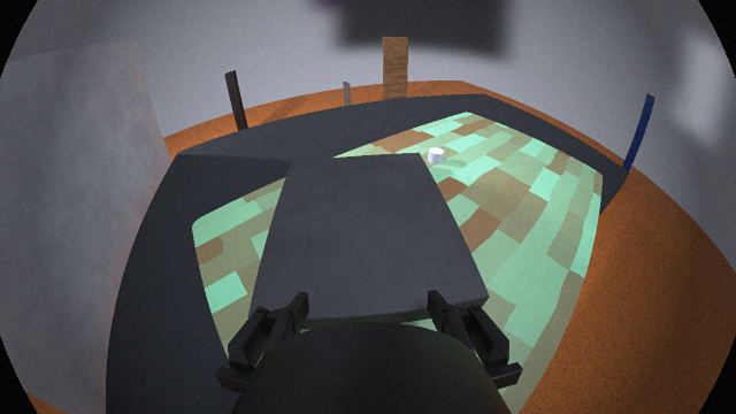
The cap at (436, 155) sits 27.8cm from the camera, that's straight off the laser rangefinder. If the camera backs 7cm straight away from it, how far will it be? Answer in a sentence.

That comes to 34.8cm.

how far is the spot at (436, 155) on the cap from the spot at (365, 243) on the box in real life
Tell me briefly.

16.2cm

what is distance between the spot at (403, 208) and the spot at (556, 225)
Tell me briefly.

16.4cm

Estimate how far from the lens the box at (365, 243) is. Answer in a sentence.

That's 16.9cm.

